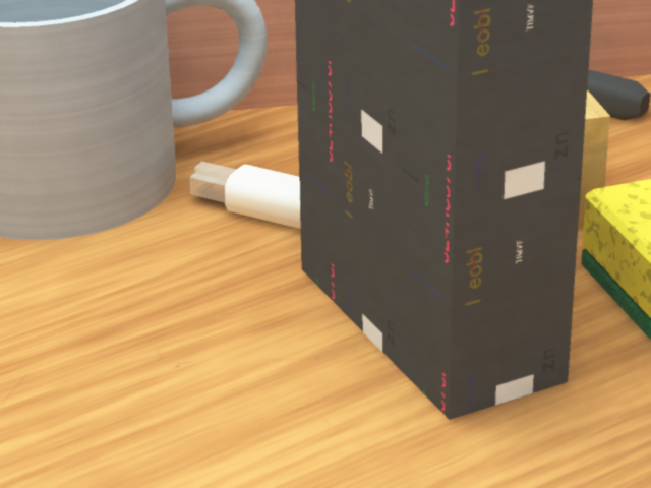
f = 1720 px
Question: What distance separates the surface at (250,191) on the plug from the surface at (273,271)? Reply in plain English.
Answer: approx 3.6 cm

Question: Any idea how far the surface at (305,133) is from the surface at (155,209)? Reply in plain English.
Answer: About 8.7 cm.

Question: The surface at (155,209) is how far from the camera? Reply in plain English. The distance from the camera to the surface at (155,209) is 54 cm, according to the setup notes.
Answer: No need to estimate: it's 54 cm.

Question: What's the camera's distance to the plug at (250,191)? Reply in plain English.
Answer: The camera is 52.7 cm from the plug at (250,191).

